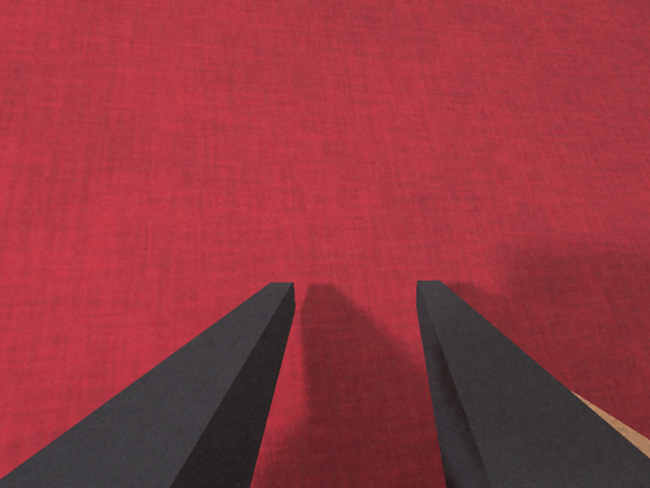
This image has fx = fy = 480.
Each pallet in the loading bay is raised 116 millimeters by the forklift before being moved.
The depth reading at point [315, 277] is 173 millimeters.
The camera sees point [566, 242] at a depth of 200 millimeters.
